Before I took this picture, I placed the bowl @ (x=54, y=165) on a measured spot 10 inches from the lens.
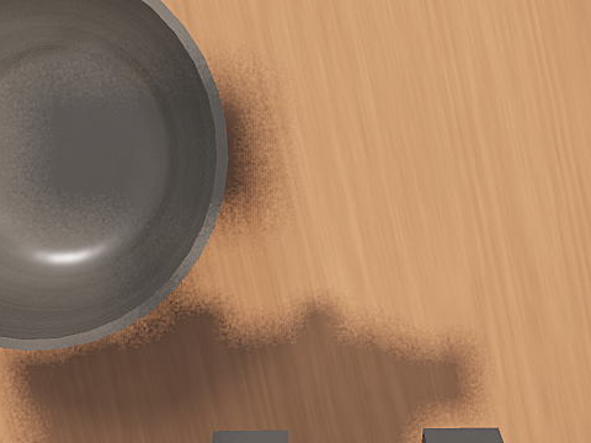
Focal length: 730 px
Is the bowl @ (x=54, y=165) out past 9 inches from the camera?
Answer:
Yep
